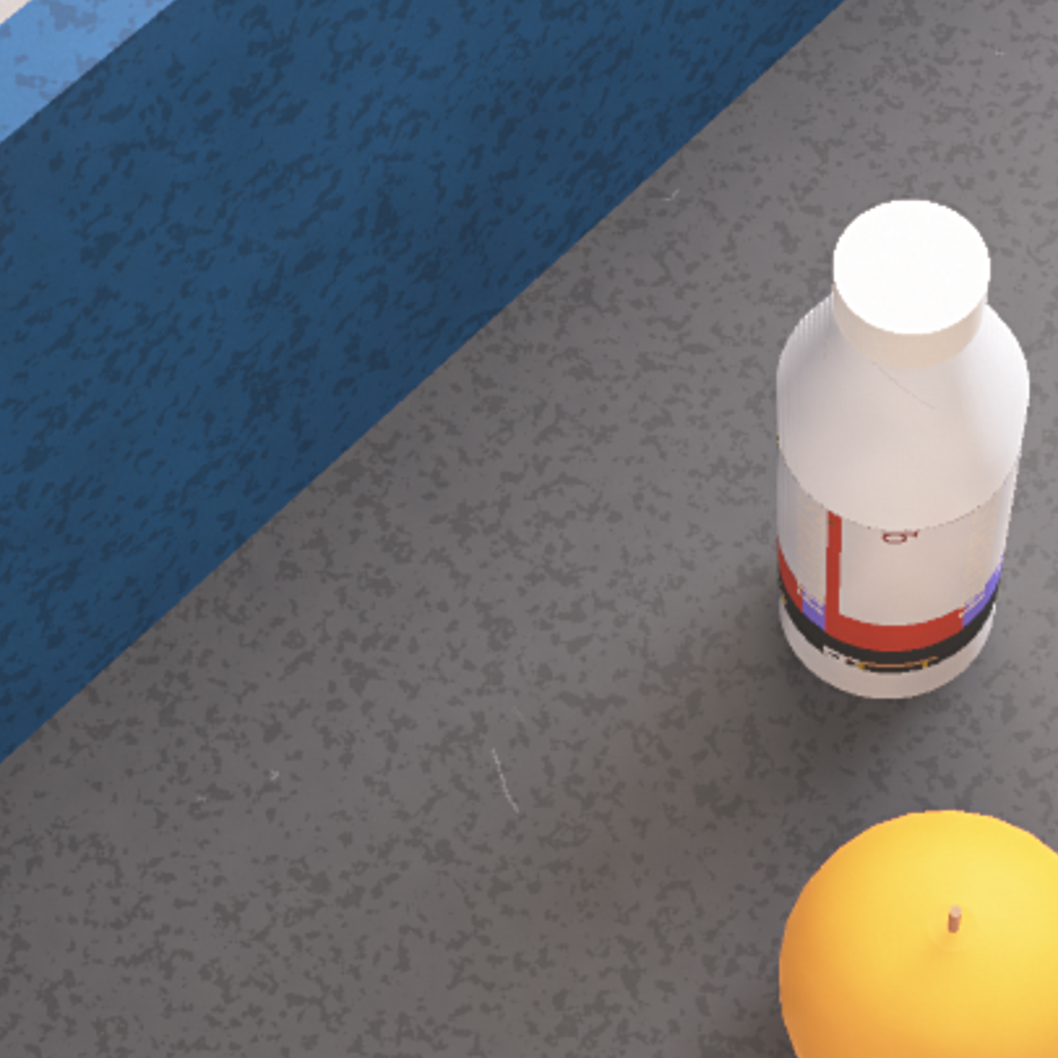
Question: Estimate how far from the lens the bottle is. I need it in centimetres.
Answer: ~53.2 centimetres

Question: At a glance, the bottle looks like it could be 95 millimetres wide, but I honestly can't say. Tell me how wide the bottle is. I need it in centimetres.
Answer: ~5 centimetres

